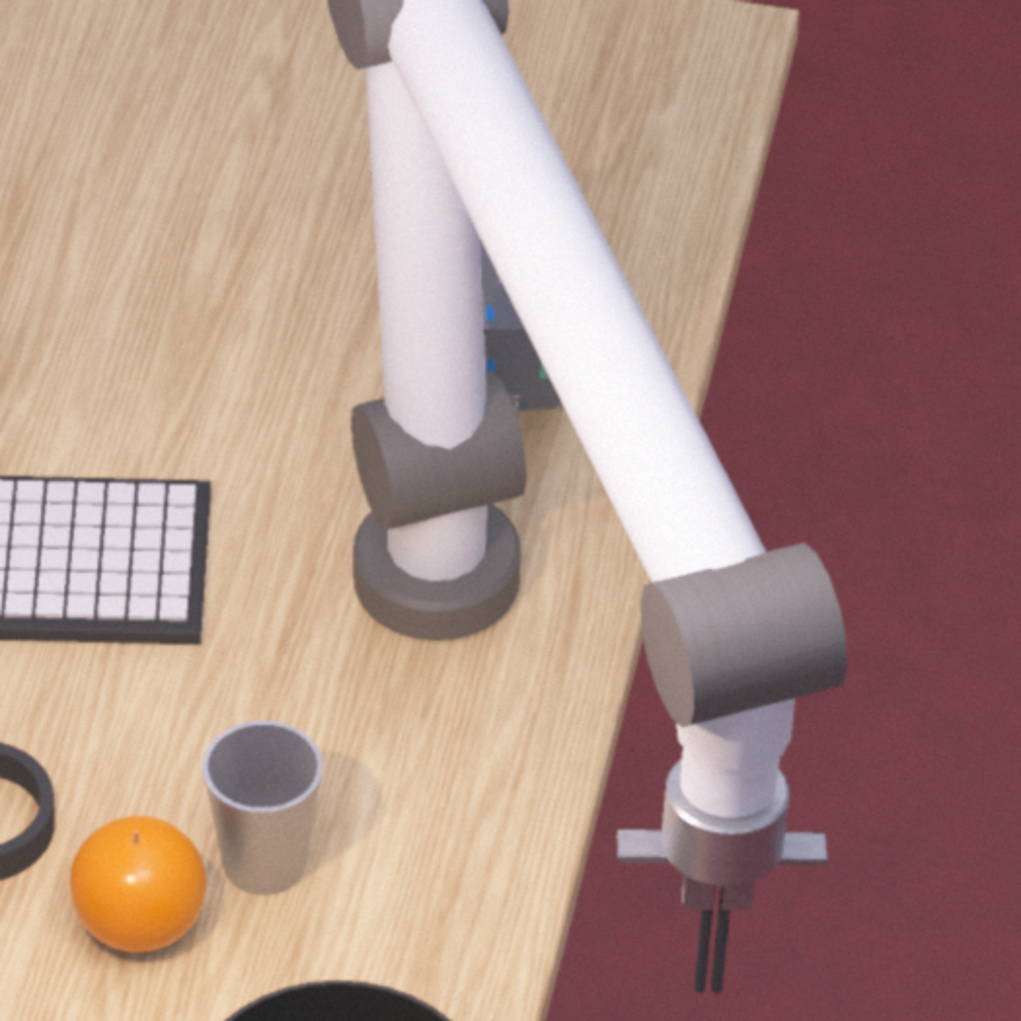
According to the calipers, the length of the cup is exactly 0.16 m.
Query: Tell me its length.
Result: 0.16 m
